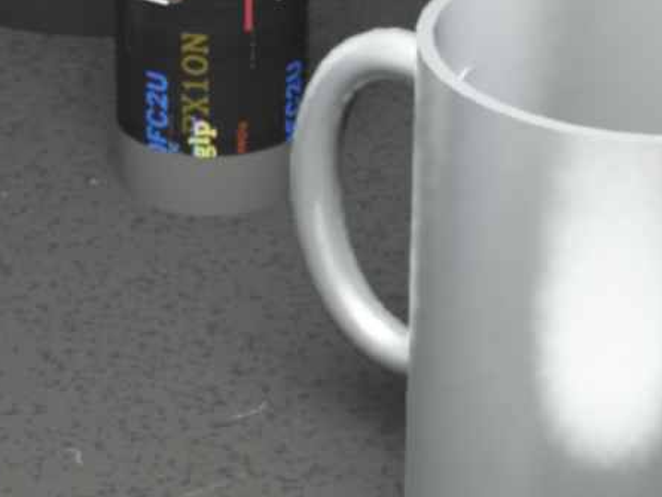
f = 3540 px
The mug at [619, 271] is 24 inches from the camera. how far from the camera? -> The answer is 24 inches.
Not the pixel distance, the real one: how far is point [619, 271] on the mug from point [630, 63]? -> Straight line: 3.3 inches.
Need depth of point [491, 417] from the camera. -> The depth is 25 inches.
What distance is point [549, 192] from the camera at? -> 23.9 inches from the camera.
